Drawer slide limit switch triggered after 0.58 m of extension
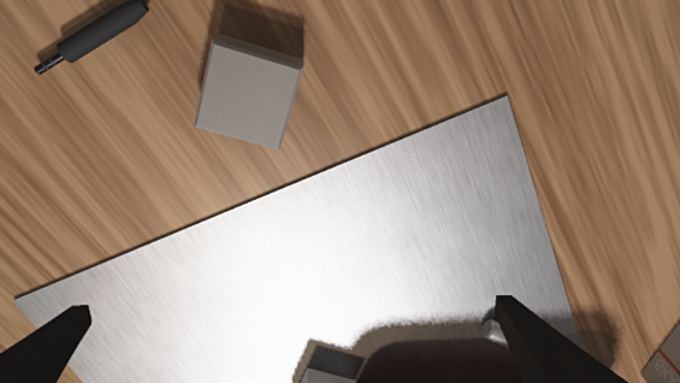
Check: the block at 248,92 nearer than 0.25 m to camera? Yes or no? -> Yes
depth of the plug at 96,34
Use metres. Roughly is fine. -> 0.19 m
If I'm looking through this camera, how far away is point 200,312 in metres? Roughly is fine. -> 0.25 m
